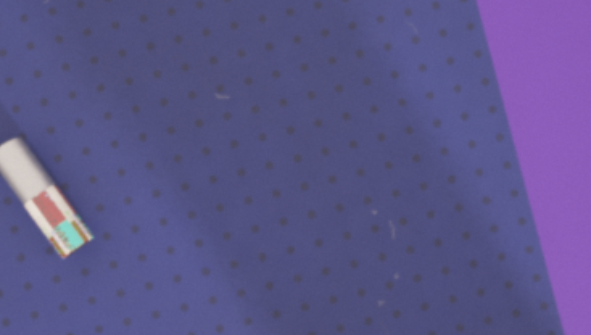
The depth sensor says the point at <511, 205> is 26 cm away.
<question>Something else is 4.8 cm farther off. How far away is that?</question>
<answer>30.8 cm</answer>
